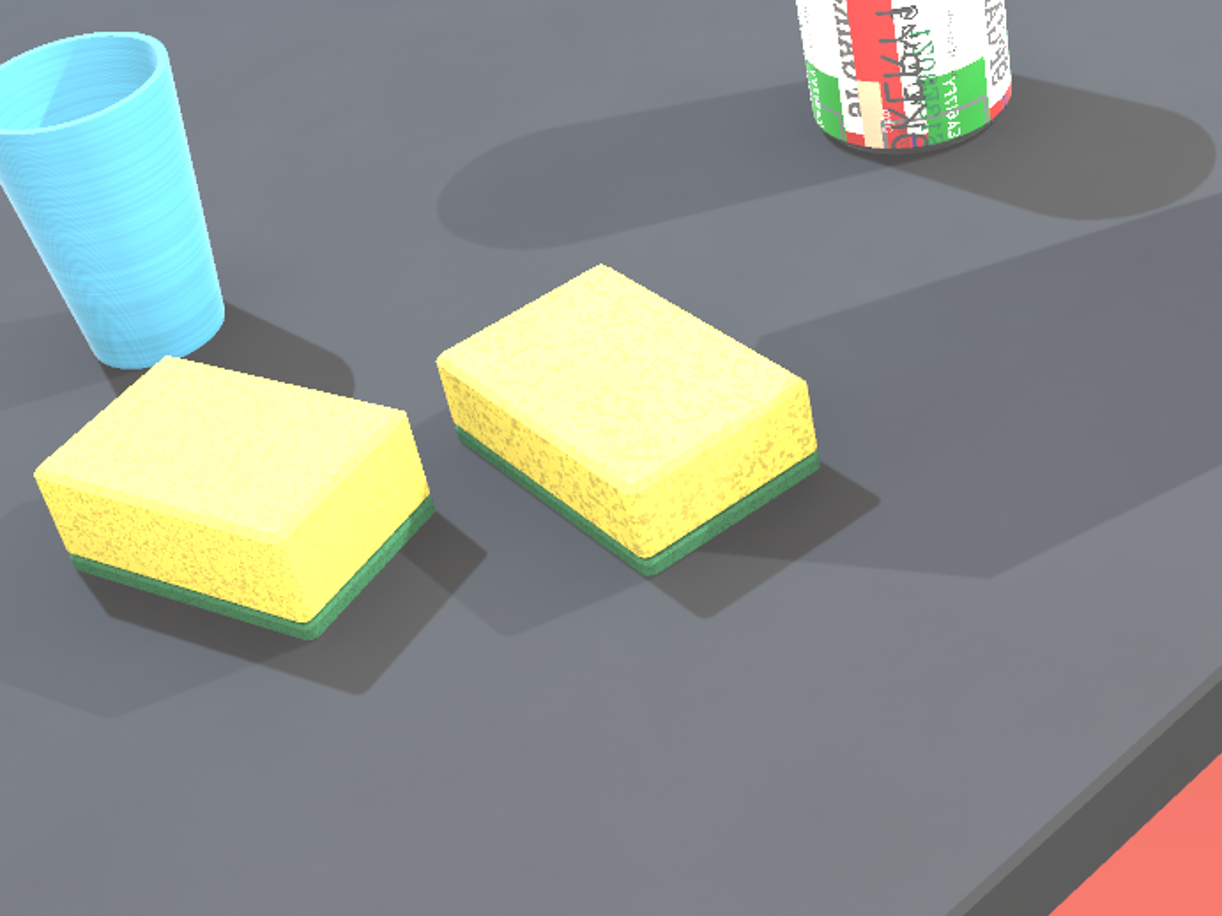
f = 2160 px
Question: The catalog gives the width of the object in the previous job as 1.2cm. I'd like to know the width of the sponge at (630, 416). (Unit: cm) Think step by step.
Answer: Distance from the camera ≈ 64.7 cm
Endpoints: (557, 509), (697, 318)
Apparent size = √((697 − 557)² + (509 − 318)²) = 237 px
Actual size = distance from the camera × apparent size / focal length = 64.7 × 237 / 2160 = 7.1 cm
